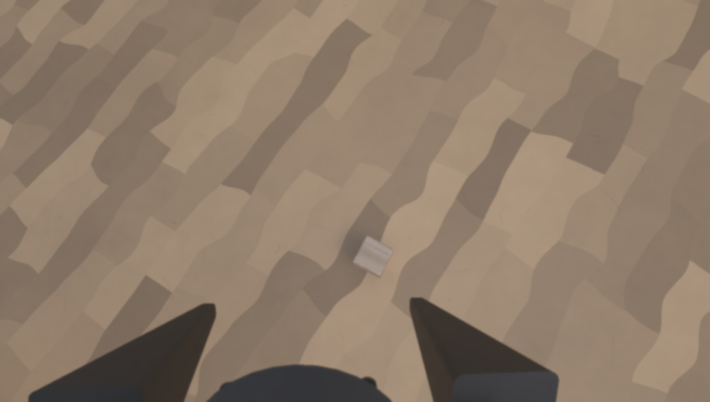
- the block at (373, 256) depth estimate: 24.5 centimetres
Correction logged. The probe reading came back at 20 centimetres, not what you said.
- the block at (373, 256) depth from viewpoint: 20 centimetres
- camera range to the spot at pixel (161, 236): 22.6 centimetres
